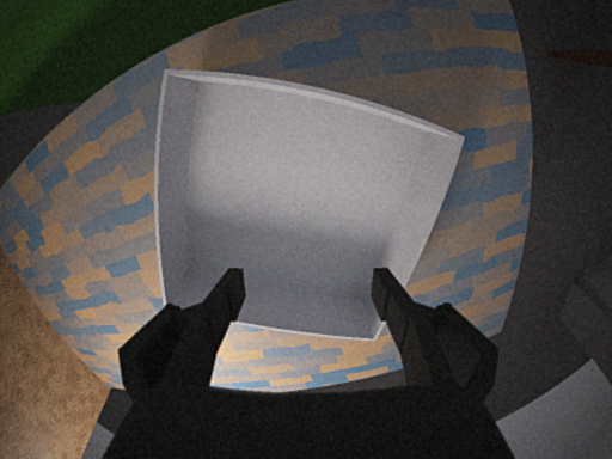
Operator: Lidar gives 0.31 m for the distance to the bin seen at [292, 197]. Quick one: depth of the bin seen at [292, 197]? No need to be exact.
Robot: 0.31 m
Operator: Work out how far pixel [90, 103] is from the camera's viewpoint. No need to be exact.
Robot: 0.24 m
